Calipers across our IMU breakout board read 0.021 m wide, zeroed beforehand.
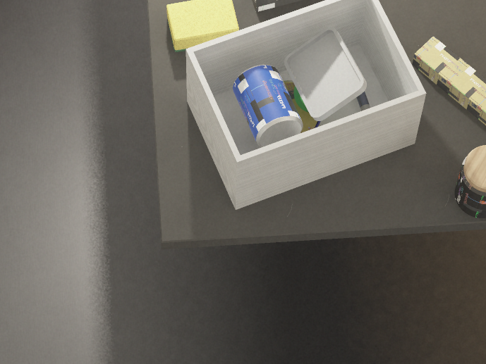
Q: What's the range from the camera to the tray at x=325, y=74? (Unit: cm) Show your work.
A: True size ≈ 9.6 cm
Edge pixels: (296, 89), (352, 58)
Size in the image = √((352 - 296)² + (89 - 58)²) = 64 px
Focal length ≈ 1850 px
Distance from the camera = focal length · true size / size in the image = 1850 · 9.6 / 64 = 277.5 cm
